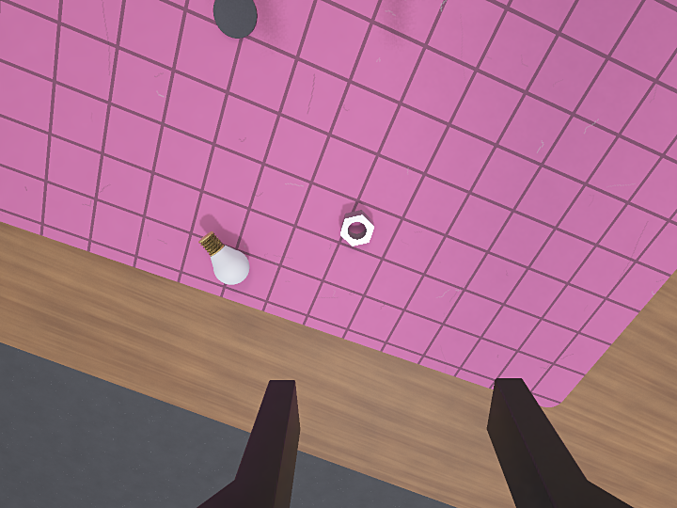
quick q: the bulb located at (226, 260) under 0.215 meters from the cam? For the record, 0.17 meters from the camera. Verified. Yep
